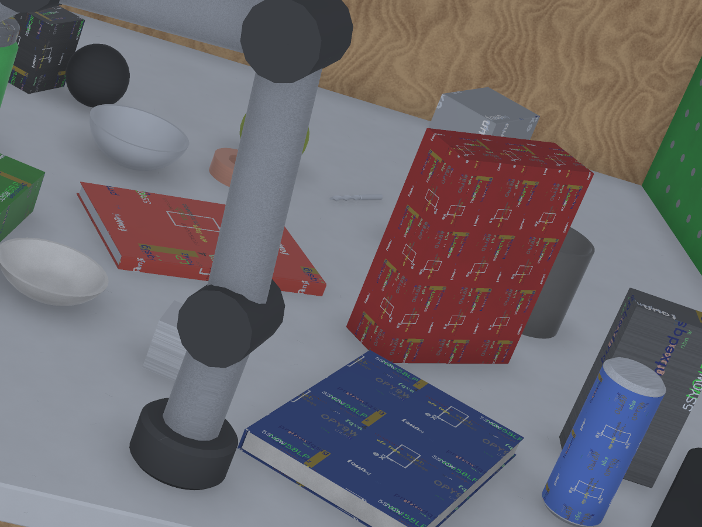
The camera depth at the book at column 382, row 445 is 138.2cm.
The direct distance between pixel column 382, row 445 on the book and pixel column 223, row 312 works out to 23.6cm.
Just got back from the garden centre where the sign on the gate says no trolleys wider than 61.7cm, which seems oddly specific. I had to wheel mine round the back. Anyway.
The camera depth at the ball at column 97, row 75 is 181.1cm.
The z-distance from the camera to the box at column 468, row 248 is 153.7cm.
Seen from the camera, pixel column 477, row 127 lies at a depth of 172.8cm.
